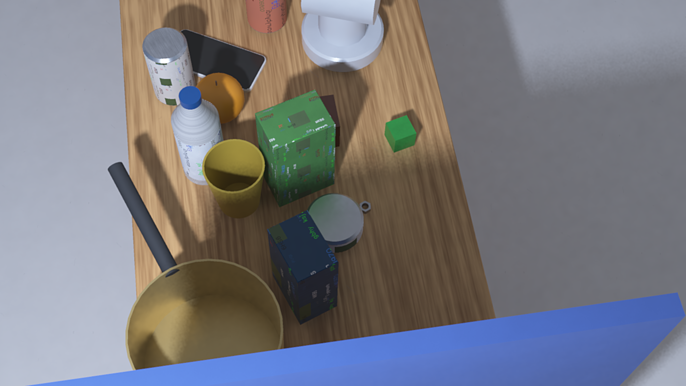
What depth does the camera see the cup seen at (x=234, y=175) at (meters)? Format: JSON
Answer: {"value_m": 1.41}
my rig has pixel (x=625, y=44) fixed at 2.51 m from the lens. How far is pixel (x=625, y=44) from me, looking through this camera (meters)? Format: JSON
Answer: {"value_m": 2.51}
